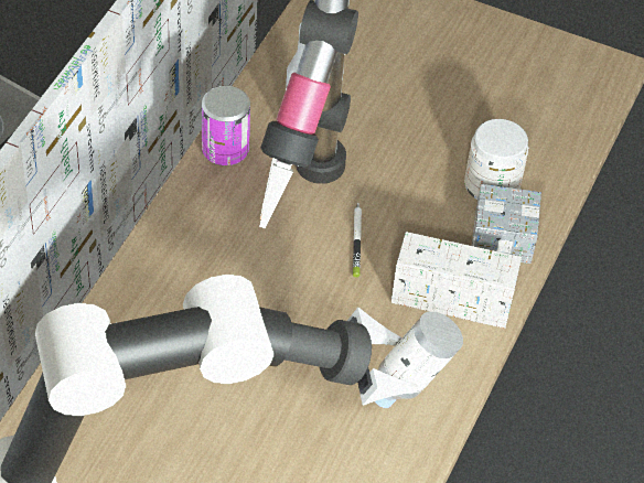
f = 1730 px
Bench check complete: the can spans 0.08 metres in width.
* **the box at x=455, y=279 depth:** 2.71 metres
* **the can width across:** 0.08 metres
